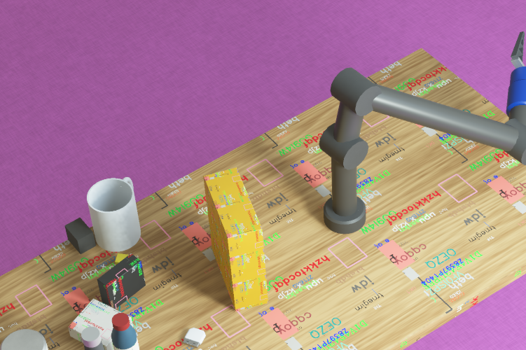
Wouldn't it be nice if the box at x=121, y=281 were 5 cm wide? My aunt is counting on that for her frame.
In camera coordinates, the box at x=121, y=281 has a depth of 254 cm.
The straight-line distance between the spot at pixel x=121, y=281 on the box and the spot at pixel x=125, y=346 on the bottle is 18 cm.
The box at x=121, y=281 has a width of 9 cm.
